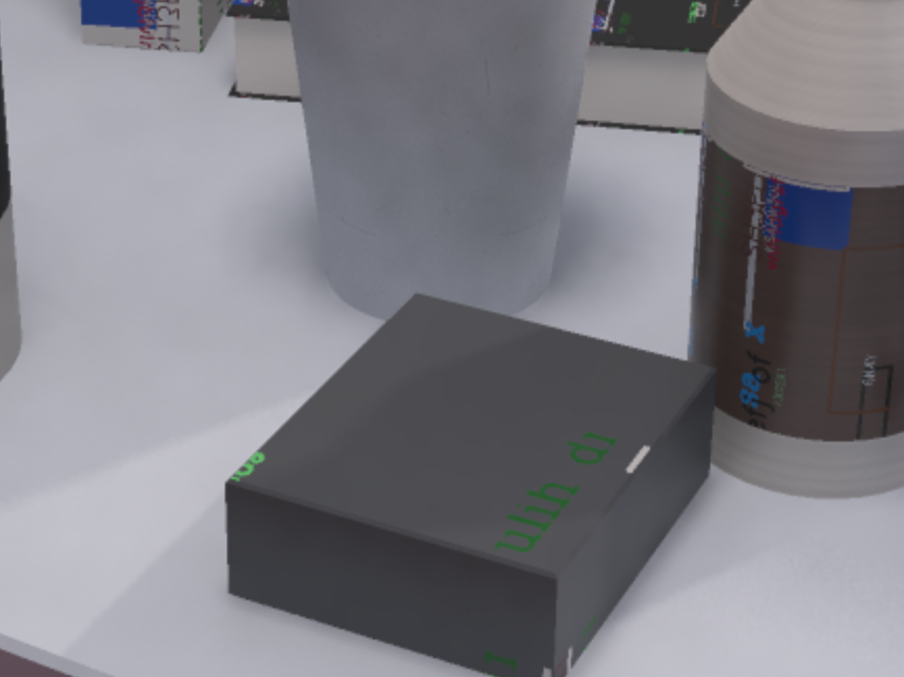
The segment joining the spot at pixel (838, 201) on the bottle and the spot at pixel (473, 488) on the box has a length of 3.8 inches.
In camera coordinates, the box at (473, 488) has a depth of 20.5 inches.
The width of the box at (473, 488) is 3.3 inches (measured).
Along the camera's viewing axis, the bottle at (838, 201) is 21.3 inches out.
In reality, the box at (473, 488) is 3.3 inches wide.
